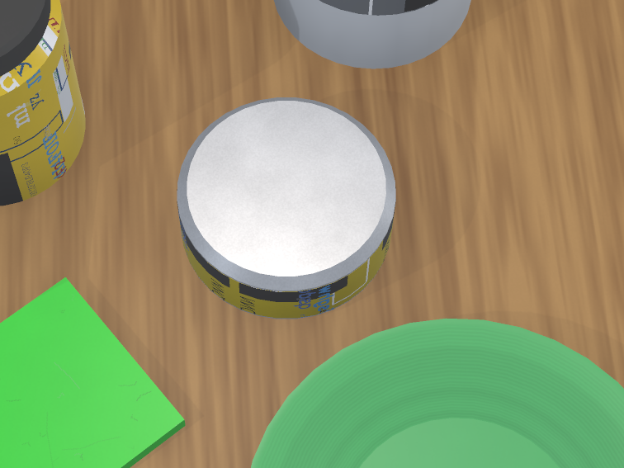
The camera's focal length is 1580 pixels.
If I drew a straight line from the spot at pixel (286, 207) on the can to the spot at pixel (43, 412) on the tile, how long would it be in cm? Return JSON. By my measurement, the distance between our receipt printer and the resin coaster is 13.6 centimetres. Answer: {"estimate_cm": 12.1}
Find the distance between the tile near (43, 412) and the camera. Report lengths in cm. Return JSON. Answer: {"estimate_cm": 59.8}
